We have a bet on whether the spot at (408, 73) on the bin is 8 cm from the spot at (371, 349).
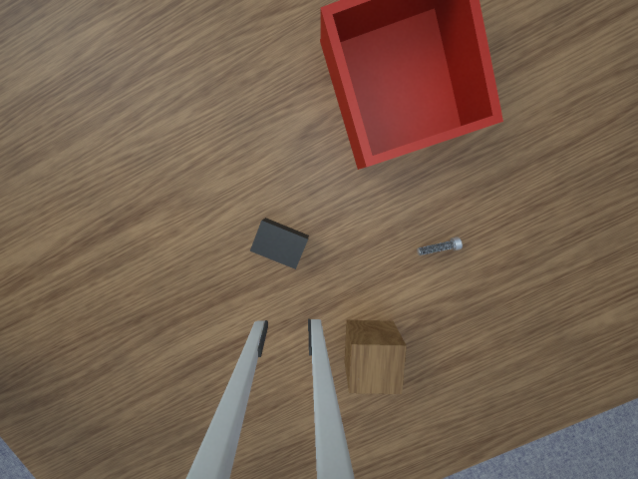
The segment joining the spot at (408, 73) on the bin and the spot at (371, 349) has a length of 24 cm.
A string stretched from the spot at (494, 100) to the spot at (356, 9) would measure 12 cm.
